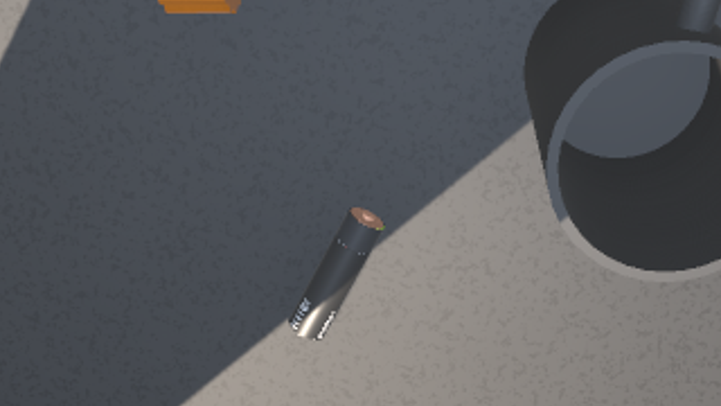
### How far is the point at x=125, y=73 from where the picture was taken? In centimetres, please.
38.8 cm

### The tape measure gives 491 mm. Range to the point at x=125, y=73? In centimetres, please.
49.1 cm

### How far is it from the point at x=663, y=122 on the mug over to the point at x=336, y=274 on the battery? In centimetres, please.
15.9 cm

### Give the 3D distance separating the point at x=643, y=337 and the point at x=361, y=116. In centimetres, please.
17.1 cm

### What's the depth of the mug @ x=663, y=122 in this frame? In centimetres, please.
47.4 cm

